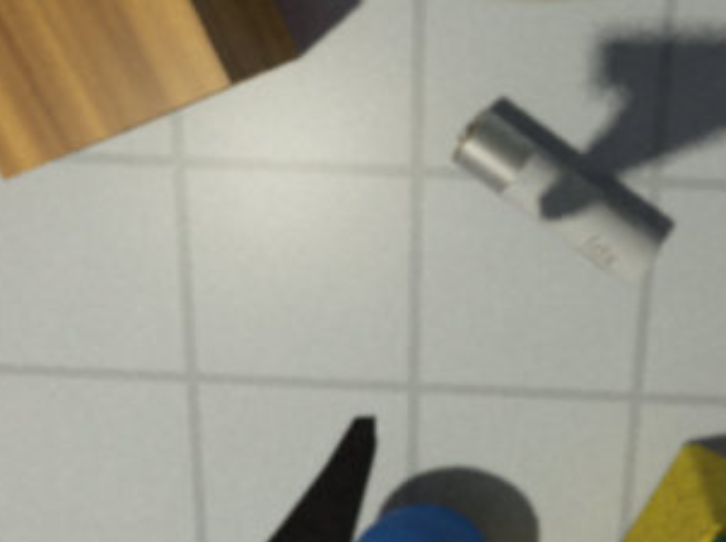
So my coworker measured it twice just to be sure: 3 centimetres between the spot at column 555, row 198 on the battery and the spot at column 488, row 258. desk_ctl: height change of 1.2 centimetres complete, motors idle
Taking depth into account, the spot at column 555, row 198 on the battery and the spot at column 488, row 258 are 3 centimetres apart.
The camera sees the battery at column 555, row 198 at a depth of 17.8 centimetres.
